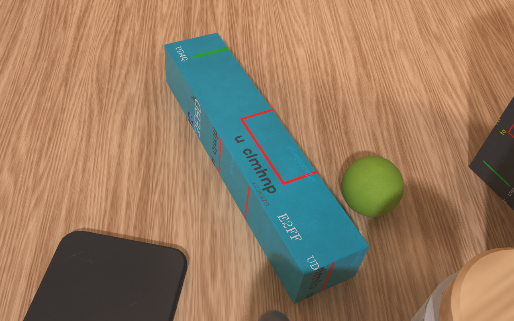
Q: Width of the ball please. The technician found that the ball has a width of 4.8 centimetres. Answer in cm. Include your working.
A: Actual size ≈ 4.8 cm (your figure)
Answer: 4.8 cm
